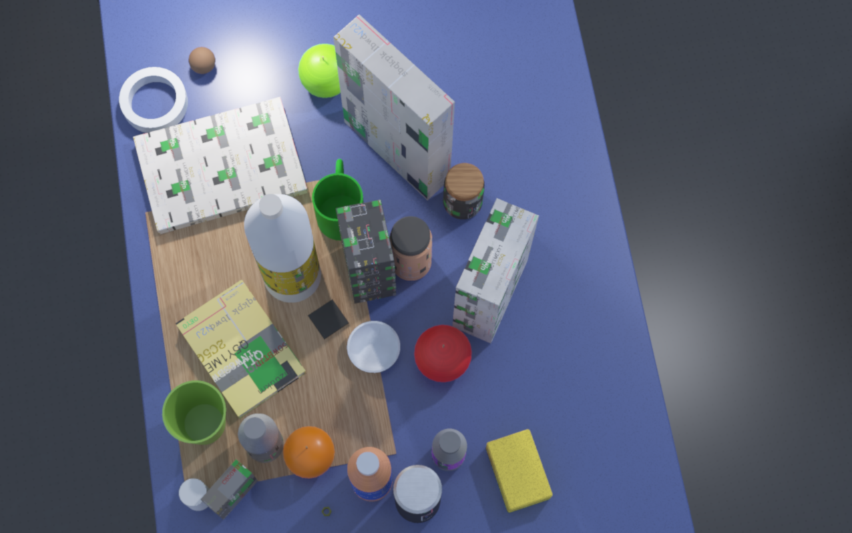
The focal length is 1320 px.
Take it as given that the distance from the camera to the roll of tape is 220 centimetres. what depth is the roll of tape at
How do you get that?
Distance = 220.0 cm (your figure)
Answer: 220.0 cm
